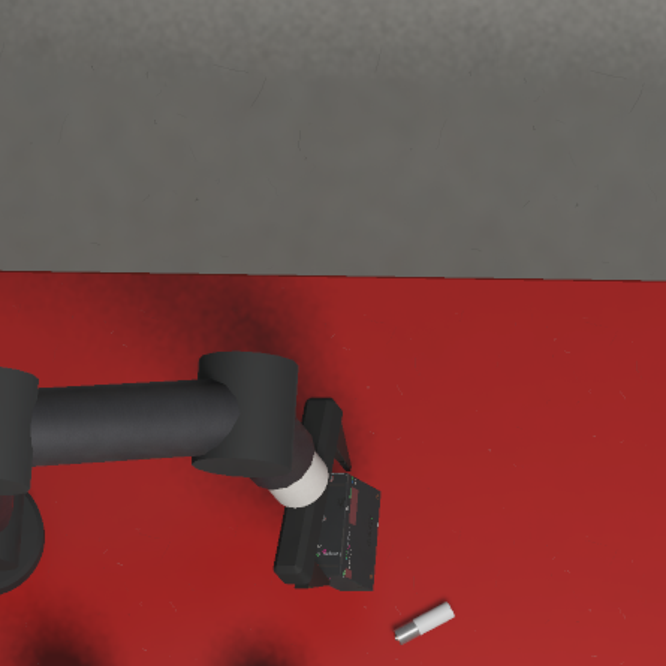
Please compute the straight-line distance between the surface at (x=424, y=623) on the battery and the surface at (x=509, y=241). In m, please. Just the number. 0.93
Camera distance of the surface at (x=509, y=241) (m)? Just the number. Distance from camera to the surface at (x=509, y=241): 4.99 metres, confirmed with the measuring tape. 4.99
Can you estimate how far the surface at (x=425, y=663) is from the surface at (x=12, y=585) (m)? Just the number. 0.37
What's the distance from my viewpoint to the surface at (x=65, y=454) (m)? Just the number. 3.59
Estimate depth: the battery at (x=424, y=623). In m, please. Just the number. 4.04
